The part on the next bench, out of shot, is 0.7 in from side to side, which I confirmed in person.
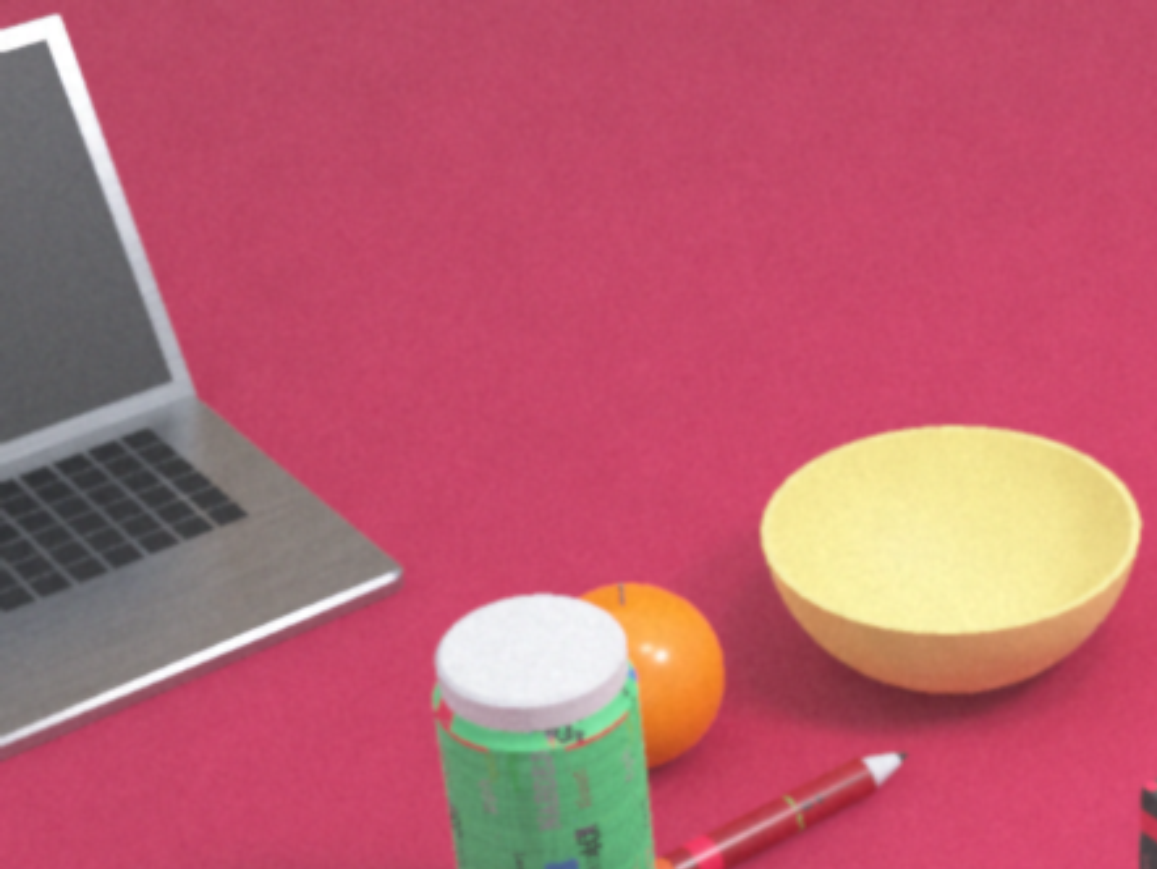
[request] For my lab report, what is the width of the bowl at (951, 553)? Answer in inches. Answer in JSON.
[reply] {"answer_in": 6.5}
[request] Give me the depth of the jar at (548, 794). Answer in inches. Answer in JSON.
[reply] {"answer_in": 42}
